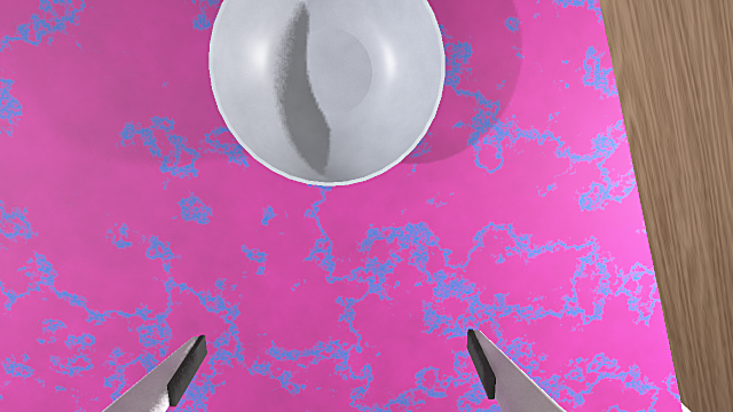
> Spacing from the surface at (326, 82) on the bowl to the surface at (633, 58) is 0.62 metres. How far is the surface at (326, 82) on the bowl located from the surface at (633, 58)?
0.62 metres
